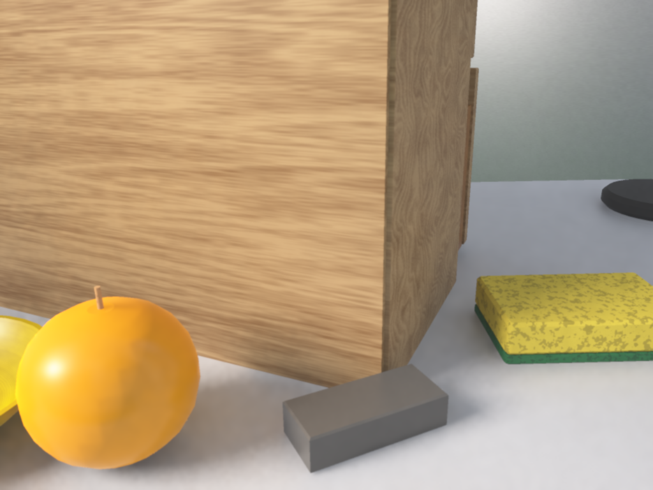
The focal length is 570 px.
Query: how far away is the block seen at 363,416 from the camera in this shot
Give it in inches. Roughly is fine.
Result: 10 inches
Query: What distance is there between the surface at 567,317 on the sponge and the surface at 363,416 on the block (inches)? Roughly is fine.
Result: 6 inches
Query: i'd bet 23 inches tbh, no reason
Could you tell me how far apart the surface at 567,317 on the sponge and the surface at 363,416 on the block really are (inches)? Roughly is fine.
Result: 6 inches
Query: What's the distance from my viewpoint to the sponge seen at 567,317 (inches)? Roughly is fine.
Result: 13 inches
